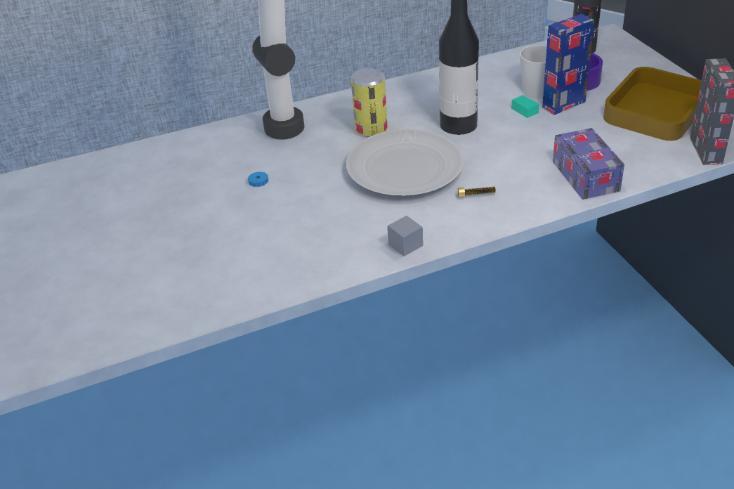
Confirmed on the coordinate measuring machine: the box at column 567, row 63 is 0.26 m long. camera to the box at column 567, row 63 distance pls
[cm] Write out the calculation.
True size = 26.0 cm, as given
Edges: (564, 110), (571, 16)
Size in the image = √((571 − 564)² + (110 − 16)²) = 94 px
Focal length ≈ 850 px
Depth = focal length × true size ÷ size in the image = 850 × 26.0 ÷ 94 = 235.1 cm
